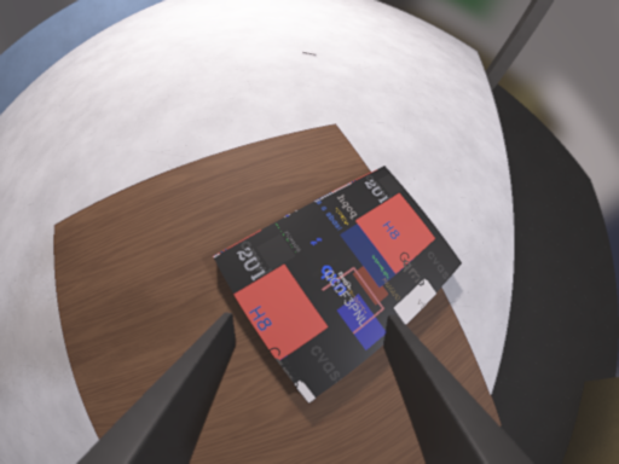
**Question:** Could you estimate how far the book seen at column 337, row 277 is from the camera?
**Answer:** 18.3 centimetres

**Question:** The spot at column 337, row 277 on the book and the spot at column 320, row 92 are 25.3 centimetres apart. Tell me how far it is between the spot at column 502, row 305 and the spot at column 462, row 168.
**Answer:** 18.7 centimetres

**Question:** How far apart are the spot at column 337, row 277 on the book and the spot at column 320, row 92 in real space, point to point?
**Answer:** 25.3 centimetres

